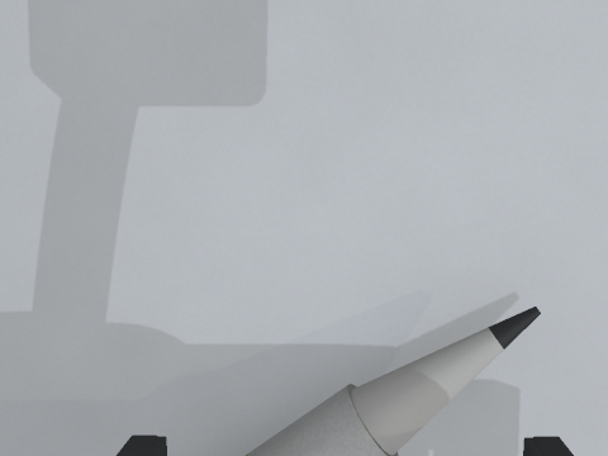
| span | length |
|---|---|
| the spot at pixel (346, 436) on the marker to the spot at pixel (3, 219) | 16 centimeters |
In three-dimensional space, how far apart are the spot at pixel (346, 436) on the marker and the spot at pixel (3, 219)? 16 centimeters
